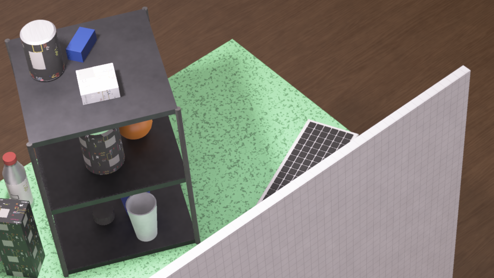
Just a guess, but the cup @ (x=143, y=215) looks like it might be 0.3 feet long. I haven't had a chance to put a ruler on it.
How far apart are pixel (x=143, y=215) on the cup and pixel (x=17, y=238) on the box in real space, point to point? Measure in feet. I'd say 0.9 feet.
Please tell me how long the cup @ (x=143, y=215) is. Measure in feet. Approximately 0.4 feet.
